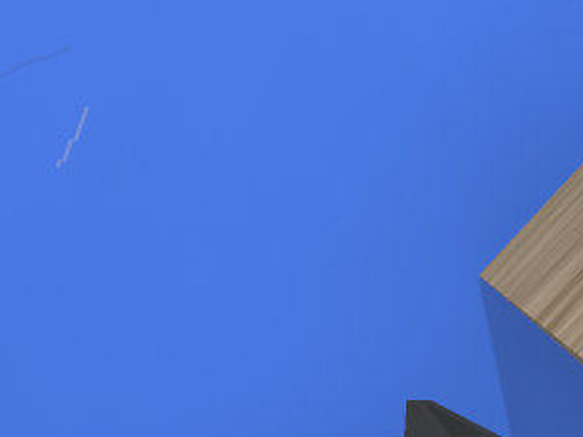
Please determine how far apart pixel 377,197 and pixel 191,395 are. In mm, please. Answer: Looks like 53 mm.
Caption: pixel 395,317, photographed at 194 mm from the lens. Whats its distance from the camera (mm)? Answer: You said it's 194 mm.
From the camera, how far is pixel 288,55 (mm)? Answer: That's 179 mm.
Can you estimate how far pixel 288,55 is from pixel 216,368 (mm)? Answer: I get 62 mm.
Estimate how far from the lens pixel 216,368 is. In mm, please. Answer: That's 190 mm.
